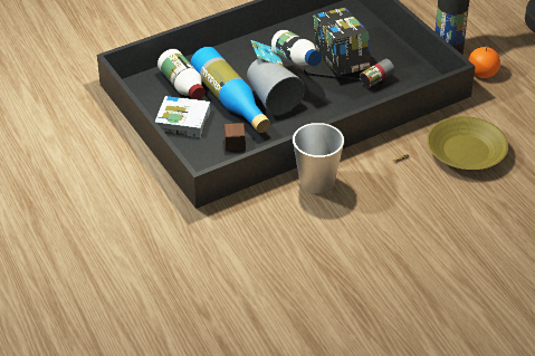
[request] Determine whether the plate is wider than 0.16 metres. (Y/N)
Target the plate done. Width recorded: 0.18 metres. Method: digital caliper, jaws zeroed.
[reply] Y
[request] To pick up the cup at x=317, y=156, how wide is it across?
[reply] 0.09 metres wide.
